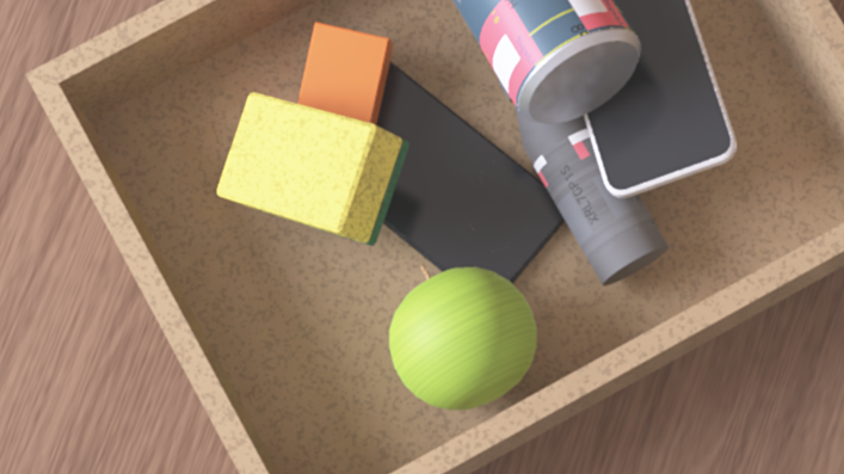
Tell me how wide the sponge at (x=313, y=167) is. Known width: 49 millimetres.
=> 49 millimetres
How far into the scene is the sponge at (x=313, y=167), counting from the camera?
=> 761 millimetres
